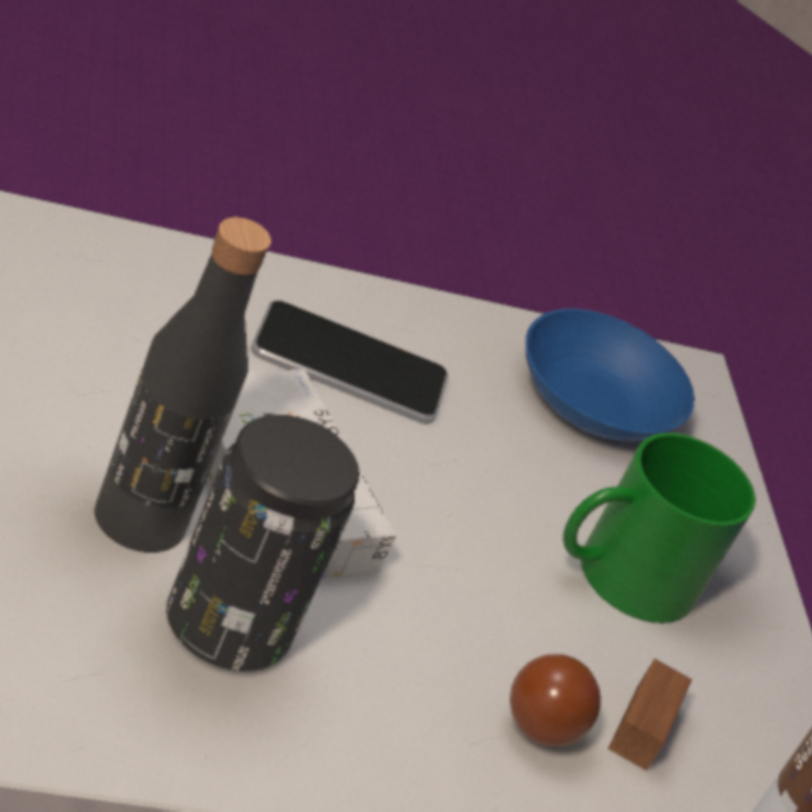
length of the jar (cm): 16
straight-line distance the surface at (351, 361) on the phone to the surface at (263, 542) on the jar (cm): 35
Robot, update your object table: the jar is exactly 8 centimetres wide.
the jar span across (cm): 8
